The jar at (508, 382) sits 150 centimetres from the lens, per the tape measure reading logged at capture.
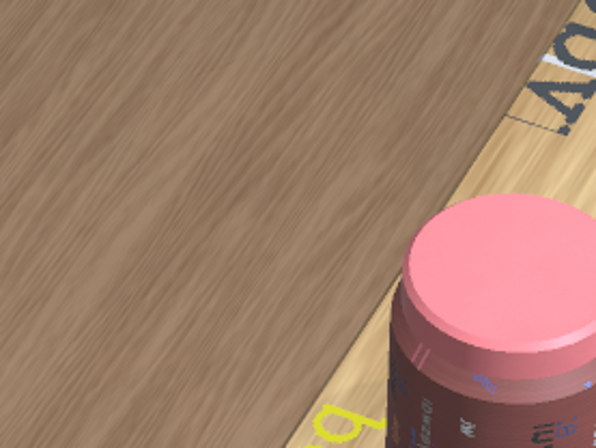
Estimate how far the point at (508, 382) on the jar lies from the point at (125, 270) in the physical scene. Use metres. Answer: Roughly 1.52 m
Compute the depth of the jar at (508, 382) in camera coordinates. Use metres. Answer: 1.5 m
